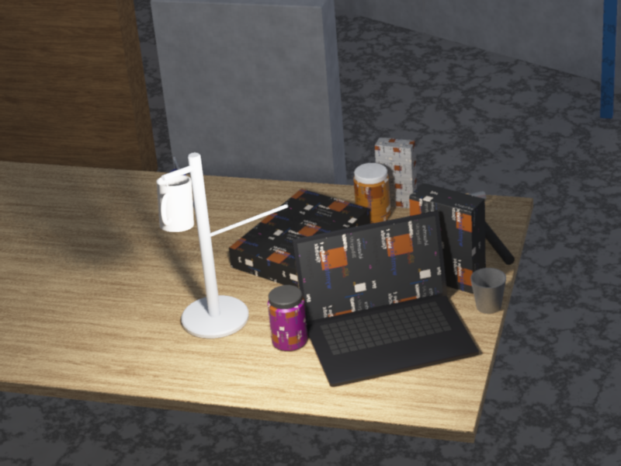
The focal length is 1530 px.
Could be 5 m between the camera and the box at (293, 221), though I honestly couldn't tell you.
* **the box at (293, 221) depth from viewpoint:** 3.6 m.
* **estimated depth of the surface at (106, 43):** 5.34 m.
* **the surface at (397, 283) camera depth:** 3.34 m.
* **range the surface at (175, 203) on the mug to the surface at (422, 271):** 0.58 m.
